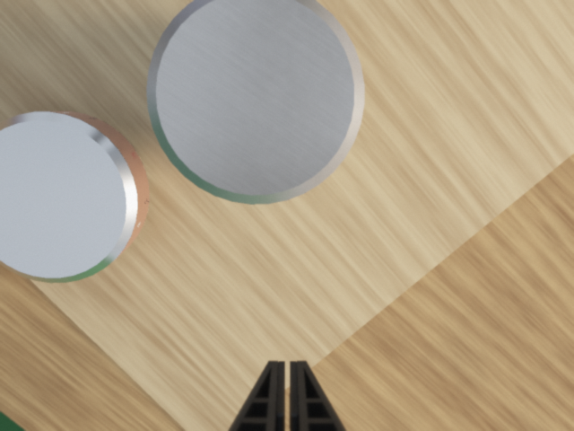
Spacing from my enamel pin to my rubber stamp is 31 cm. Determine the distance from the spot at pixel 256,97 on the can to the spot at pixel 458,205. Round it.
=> Straight line: 16 cm.
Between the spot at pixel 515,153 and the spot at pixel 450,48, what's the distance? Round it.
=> That's roughly 7 cm.
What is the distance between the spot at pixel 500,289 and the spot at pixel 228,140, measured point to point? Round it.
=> Around 21 cm.
